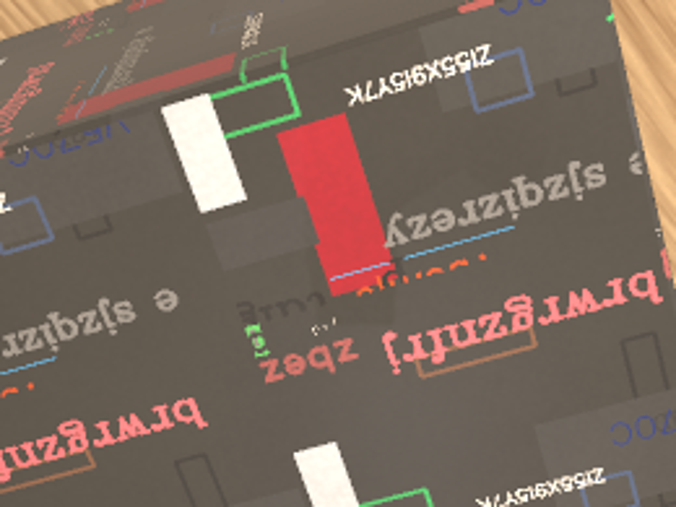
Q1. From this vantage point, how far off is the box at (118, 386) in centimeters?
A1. 13.7 cm.

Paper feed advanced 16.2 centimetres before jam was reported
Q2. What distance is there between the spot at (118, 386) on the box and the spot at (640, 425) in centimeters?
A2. 6 cm.

